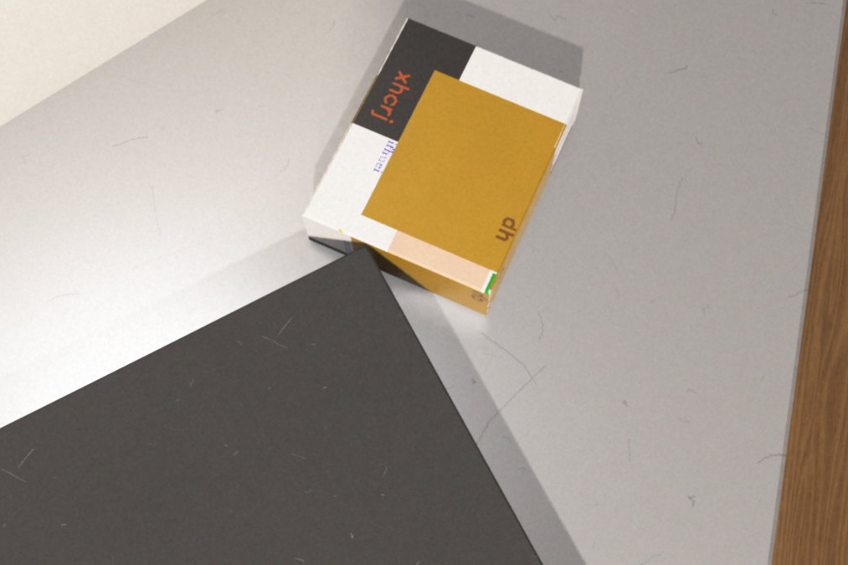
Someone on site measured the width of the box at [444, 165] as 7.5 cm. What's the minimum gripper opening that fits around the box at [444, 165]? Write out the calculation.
Actual span ~ 7.5 cm, as given
No estimate is needed, so the answer is 7.5 cm.
